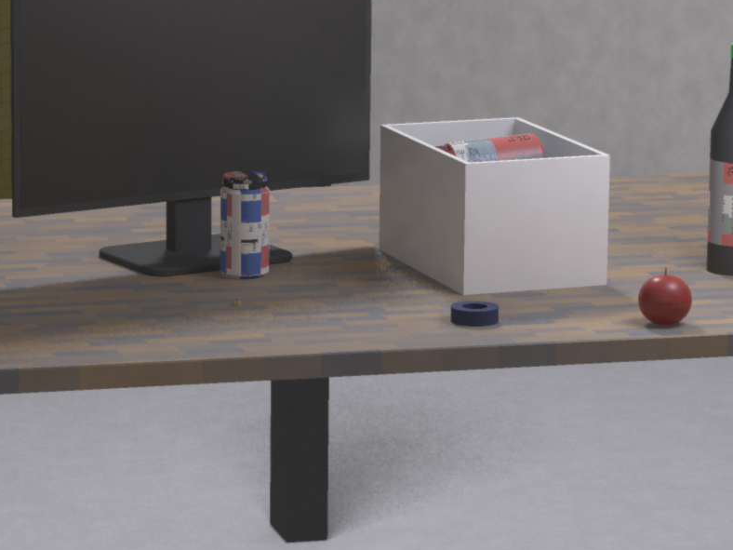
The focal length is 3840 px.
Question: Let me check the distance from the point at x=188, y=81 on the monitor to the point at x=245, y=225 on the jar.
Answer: 0.22 meters

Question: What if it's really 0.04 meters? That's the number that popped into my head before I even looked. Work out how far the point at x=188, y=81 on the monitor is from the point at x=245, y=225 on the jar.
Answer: 0.22 meters

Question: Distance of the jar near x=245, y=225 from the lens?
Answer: 4.95 meters

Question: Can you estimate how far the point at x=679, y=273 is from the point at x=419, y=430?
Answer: 2.58 meters

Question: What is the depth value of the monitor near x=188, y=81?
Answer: 5.04 meters

